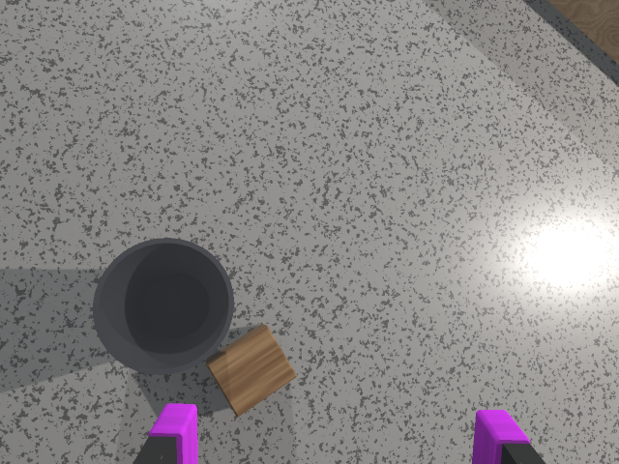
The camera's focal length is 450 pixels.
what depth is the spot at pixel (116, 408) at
12.3 in
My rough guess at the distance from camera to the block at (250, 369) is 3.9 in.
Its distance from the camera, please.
11.8 in
